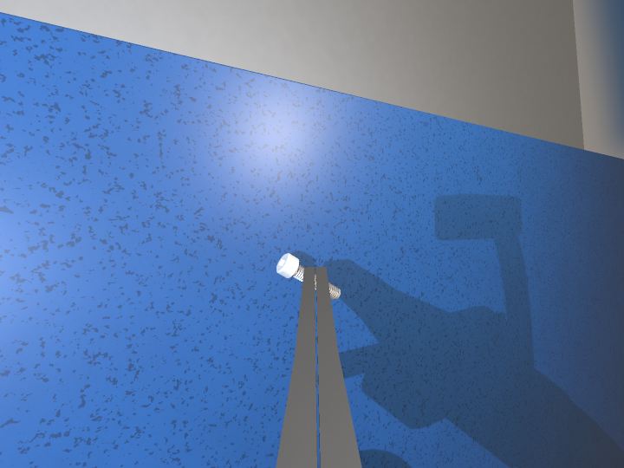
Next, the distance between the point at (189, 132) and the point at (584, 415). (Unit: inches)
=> About 24.6 inches.
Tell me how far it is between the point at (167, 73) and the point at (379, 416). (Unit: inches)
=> About 9.6 inches.
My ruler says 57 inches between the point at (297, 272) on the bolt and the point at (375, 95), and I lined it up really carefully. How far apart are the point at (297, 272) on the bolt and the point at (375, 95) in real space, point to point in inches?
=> 57 inches.
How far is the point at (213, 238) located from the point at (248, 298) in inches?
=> About 1.4 inches.
